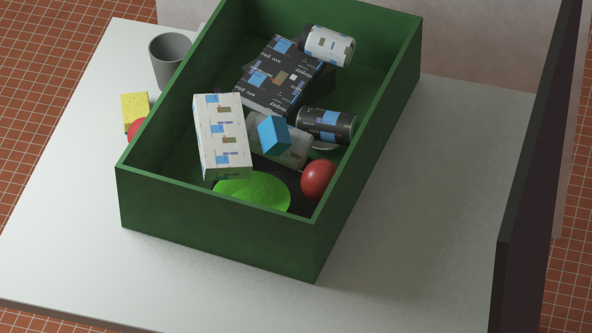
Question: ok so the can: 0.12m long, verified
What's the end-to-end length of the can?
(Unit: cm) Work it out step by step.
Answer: Physical size = 12.0 cm (given)
Answer: 12.0 cm
